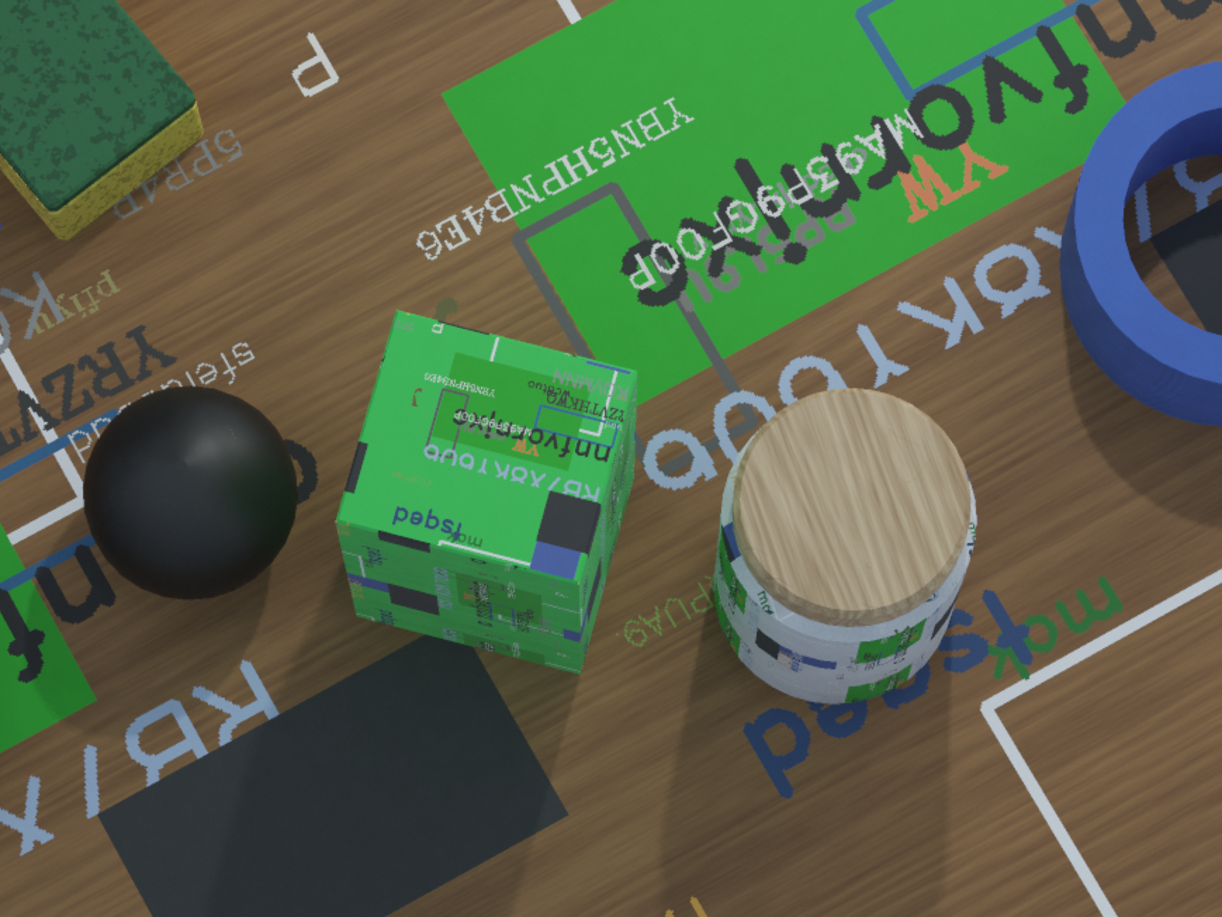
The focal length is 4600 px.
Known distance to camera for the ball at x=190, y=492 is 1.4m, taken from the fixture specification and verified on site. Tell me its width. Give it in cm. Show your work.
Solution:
Distance ≈ 140.0 cm (as stated)
Edge pixels: (88, 526), (290, 459)
Size in the image = √((290 - 88)² + (526 - 459)²) = 213 px
Physical size = distance × size in the image / focal length = 140.0 × 213 / 4600 = 6.5 cm
